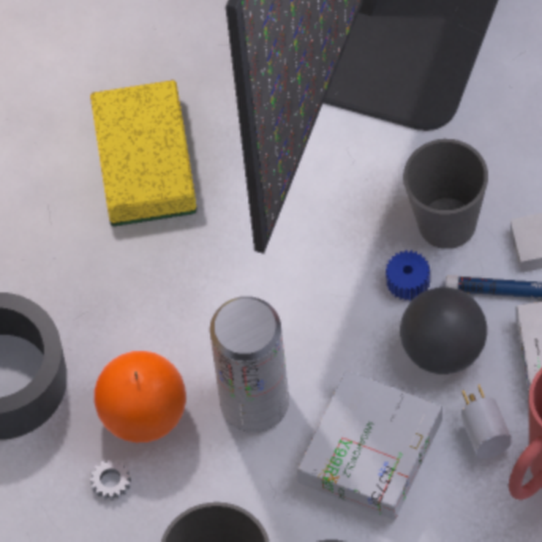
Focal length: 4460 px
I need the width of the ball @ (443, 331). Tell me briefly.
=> The ball @ (443, 331): about 6 centimeters.
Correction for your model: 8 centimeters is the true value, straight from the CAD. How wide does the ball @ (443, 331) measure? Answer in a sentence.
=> The answer is 8 centimeters.
